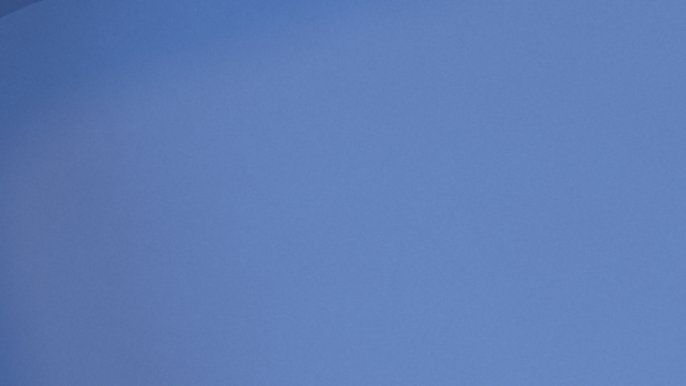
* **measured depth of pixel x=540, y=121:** 0.306 m.
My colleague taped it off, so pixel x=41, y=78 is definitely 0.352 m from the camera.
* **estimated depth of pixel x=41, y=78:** 0.352 m.
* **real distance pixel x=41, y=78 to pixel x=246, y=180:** 0.05 m.
